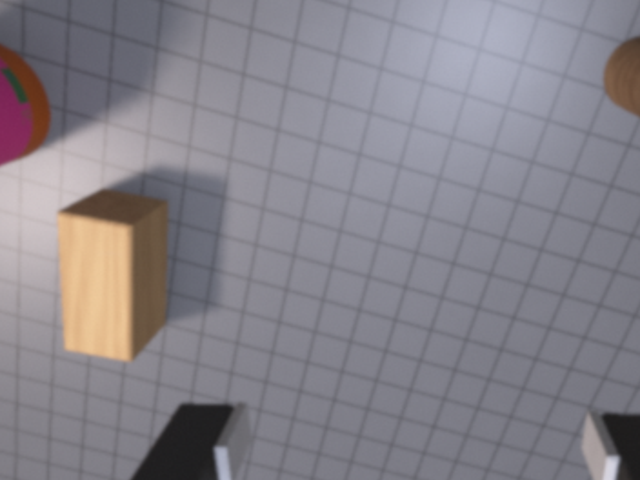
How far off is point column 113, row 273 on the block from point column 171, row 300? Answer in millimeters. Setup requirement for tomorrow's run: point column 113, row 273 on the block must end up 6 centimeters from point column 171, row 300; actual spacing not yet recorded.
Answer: 54
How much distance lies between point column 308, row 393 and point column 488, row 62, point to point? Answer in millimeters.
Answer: 196
